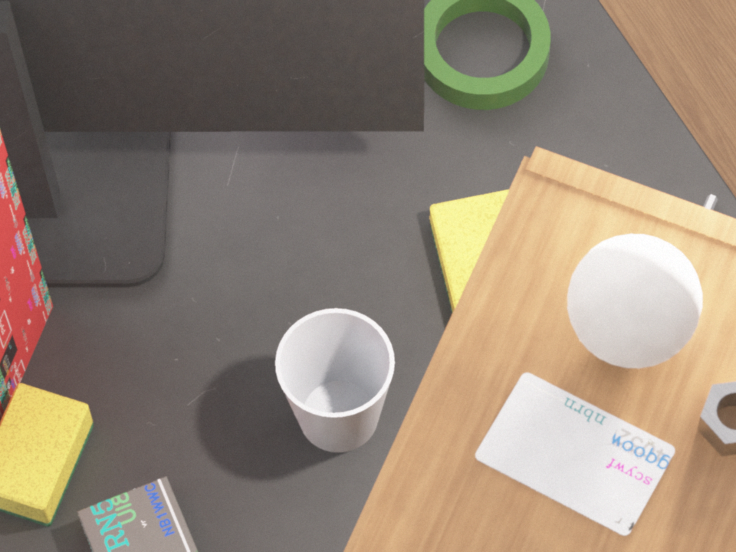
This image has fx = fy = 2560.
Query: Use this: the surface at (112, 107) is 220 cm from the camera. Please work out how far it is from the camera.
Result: 220 cm
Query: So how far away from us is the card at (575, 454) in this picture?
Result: 150 cm
